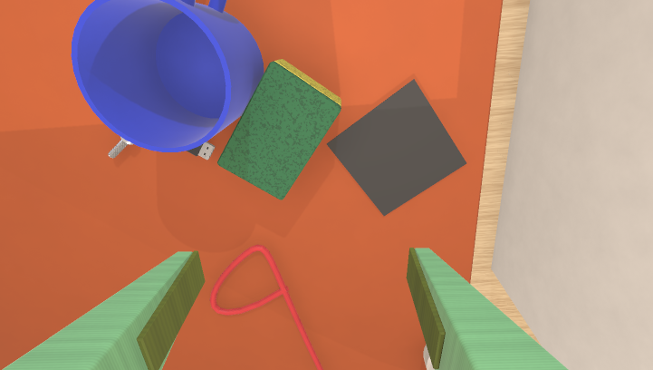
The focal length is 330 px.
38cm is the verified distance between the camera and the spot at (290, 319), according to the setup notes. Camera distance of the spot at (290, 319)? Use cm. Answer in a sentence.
The camera is 38 cm from the spot at (290, 319).
